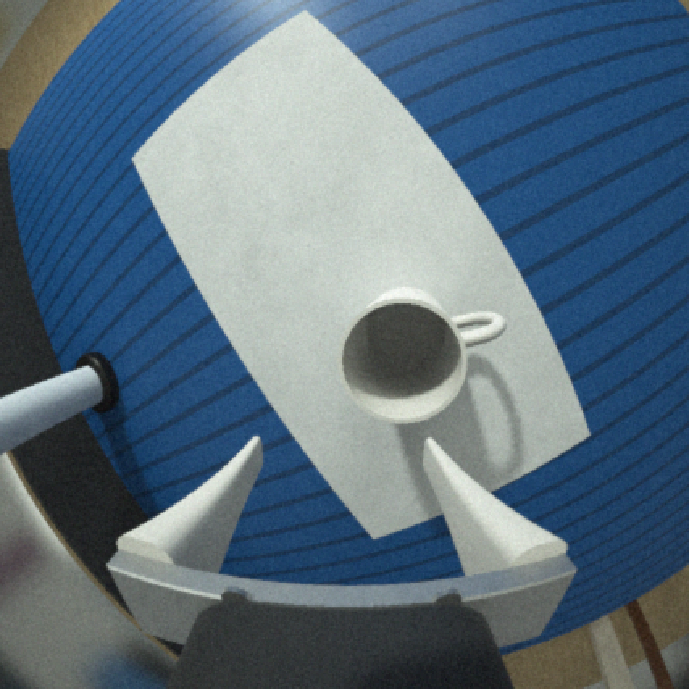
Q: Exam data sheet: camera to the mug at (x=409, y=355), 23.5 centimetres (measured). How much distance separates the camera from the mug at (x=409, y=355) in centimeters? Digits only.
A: 23.5
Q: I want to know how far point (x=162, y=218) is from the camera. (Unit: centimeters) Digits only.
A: 25.5
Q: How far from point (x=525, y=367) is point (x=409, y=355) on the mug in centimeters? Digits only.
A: 8.8
